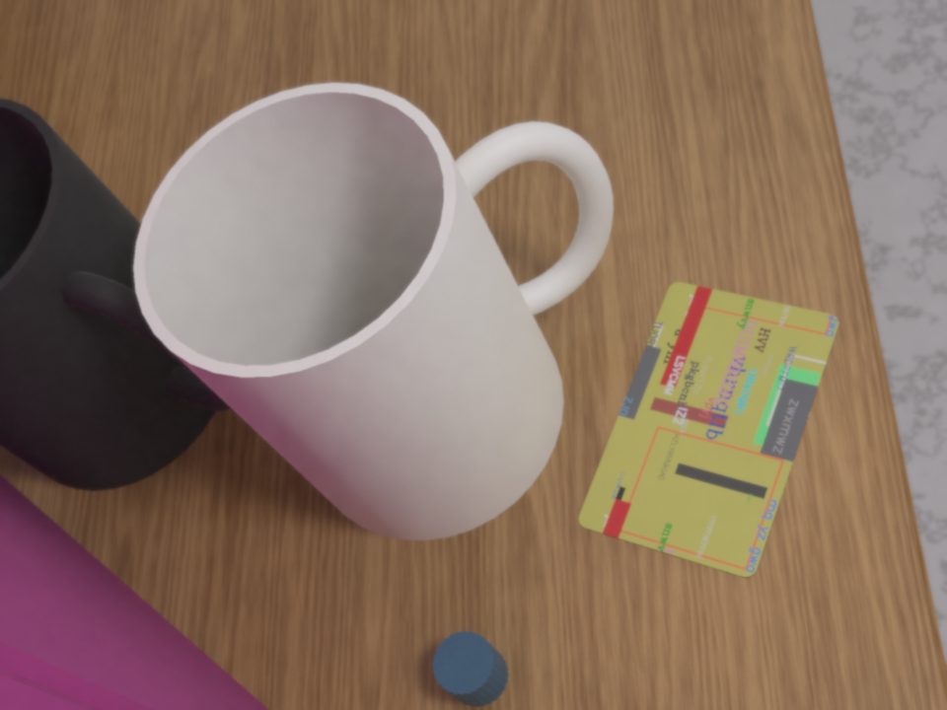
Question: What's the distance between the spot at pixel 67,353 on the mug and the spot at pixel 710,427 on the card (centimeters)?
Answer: Close to 19 centimetres.

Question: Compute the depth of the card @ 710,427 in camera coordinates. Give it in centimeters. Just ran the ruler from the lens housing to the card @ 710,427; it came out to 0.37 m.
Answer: That's 37 centimetres.

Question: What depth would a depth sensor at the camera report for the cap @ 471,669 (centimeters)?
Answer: The depth is 34.2 centimetres.

